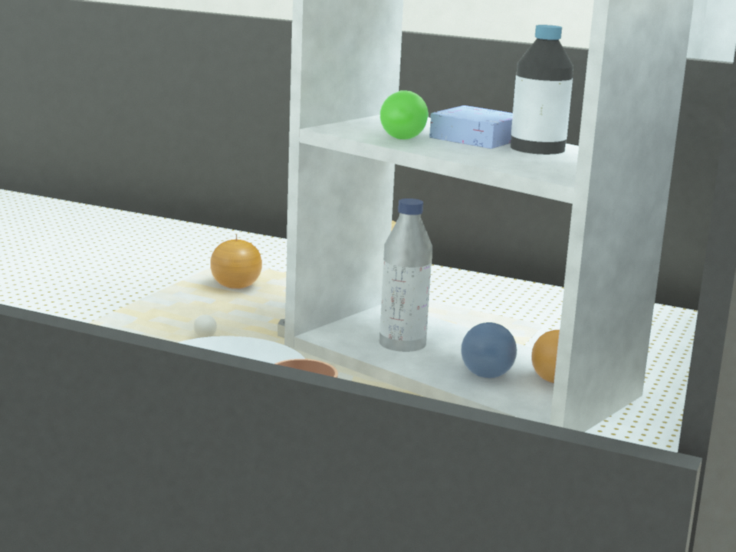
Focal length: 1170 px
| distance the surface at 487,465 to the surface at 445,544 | 75mm |
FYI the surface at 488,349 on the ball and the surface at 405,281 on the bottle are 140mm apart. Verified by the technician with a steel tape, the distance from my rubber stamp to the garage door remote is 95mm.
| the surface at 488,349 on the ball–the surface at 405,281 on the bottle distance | 140mm |
